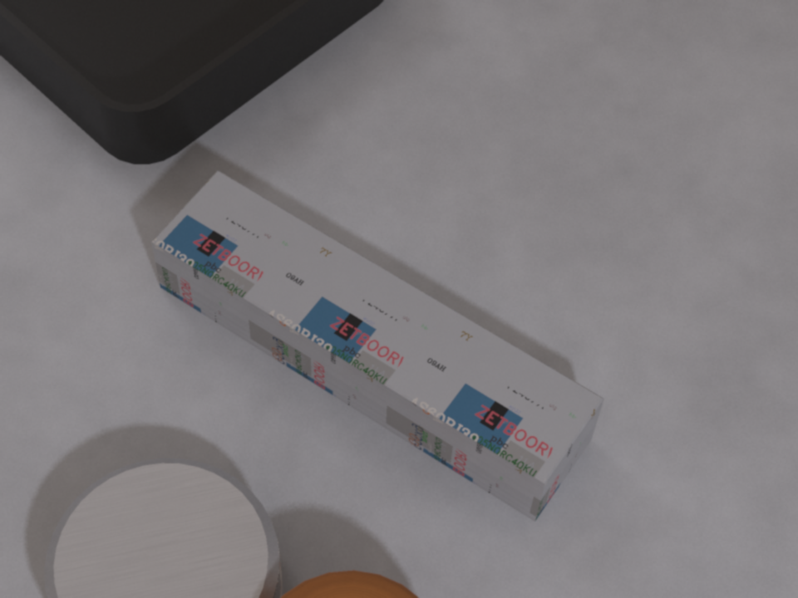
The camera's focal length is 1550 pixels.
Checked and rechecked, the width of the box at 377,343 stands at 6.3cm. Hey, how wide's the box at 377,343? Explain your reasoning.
True size = 6.3 cm (your figure)
There's nothing to calculate: the width is 6.3 cm.
